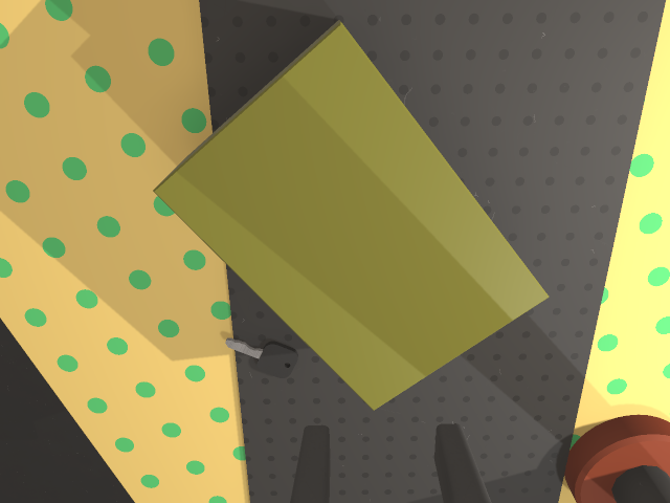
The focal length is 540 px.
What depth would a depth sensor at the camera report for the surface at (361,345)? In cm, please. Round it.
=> Around 28 centimetres
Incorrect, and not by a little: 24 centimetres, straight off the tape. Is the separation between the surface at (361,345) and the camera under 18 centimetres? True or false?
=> False
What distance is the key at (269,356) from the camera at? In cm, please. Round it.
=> Around 31 centimetres
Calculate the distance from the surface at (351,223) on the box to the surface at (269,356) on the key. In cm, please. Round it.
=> Around 12 centimetres
